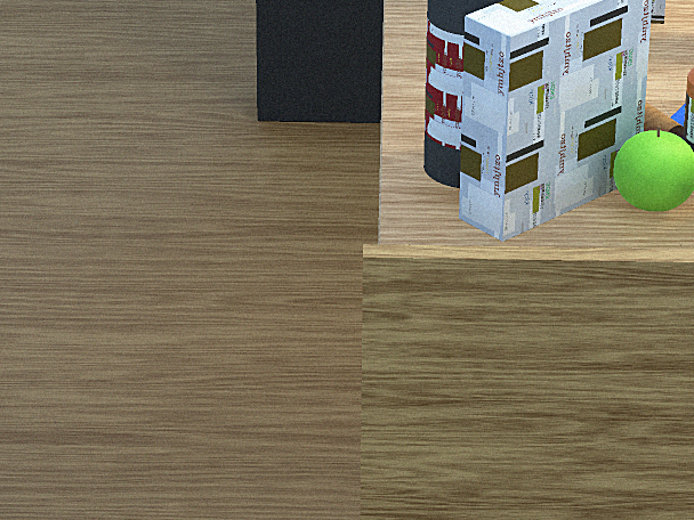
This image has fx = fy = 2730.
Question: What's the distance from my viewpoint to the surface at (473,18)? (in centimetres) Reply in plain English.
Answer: 234 cm from the camera.

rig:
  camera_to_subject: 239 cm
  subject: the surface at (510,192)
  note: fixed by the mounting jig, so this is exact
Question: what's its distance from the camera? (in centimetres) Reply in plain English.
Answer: That's 239 cm.

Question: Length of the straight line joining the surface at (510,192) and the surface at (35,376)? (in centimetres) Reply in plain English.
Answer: I get 142 cm.

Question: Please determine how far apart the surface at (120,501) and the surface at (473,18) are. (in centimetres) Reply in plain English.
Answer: It comes to 126 cm.

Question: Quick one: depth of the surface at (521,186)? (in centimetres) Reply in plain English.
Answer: That's 240 cm.

